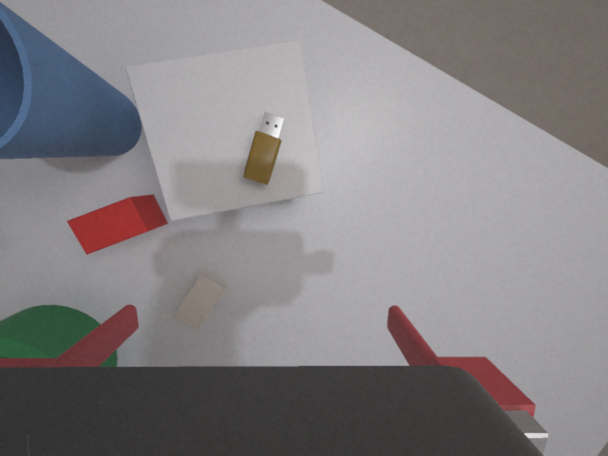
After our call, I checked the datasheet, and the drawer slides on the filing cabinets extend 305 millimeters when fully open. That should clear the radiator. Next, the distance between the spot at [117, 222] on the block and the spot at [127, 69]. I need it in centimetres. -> It comes to 10.2 cm.
